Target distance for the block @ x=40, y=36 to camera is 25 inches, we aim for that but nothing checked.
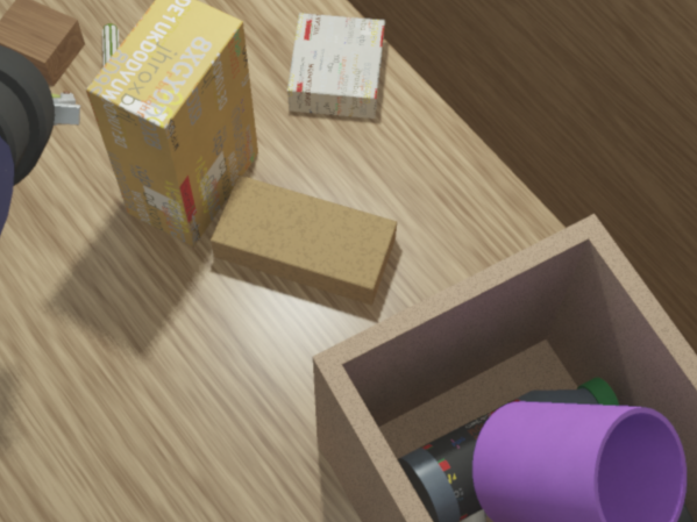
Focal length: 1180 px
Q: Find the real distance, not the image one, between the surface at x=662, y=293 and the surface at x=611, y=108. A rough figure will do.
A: It's about 12 inches.
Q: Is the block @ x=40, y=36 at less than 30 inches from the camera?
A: No.
